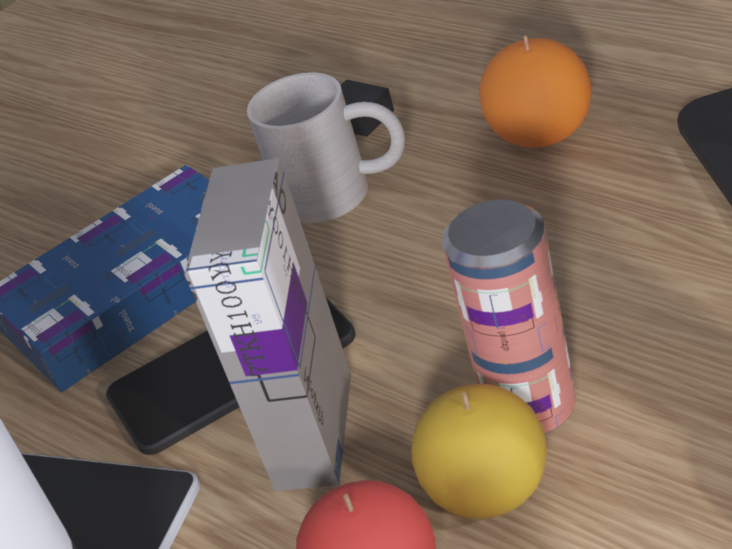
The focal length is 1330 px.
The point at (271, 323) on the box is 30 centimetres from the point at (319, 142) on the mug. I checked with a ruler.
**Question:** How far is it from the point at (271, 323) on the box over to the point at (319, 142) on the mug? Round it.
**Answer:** 30 centimetres

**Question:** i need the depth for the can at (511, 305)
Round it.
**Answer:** 78 centimetres

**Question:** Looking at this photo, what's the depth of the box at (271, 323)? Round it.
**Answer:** 78 centimetres

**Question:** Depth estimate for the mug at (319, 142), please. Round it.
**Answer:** 105 centimetres

